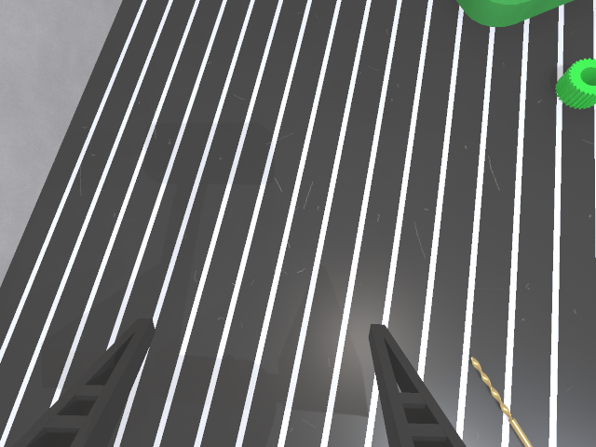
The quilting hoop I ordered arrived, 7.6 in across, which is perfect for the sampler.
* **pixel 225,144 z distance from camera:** 9.2 in
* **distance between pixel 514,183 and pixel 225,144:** 7 in
